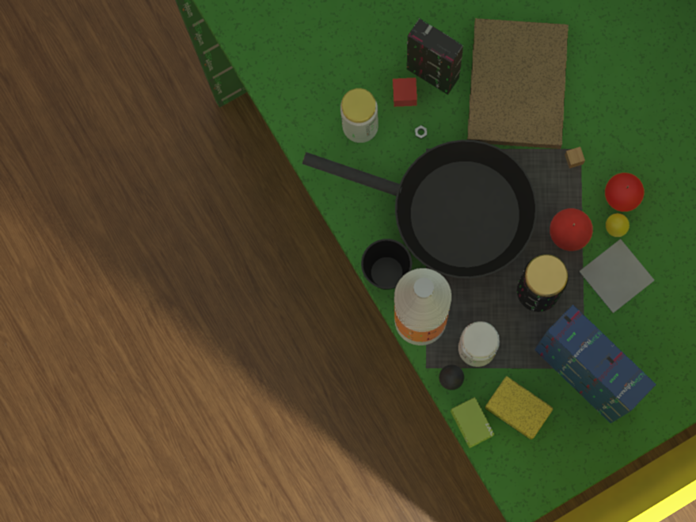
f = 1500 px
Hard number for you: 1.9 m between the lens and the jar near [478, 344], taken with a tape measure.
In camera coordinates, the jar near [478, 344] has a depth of 1.9 m.
